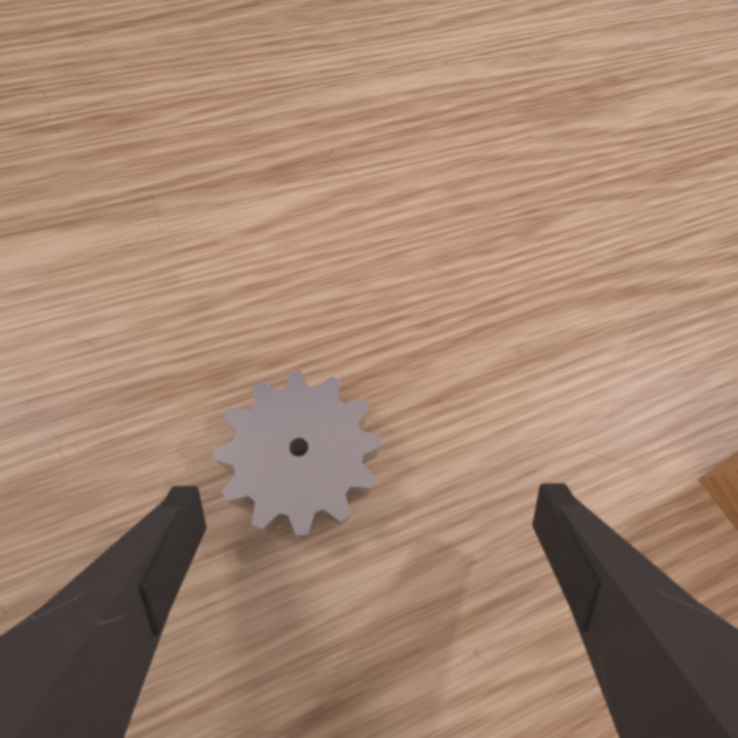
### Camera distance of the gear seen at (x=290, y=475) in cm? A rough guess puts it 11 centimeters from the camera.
13.9 cm.

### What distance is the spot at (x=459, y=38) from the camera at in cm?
26.3 cm.

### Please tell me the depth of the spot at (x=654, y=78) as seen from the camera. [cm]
26.2 cm.

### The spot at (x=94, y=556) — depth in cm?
14.2 cm.

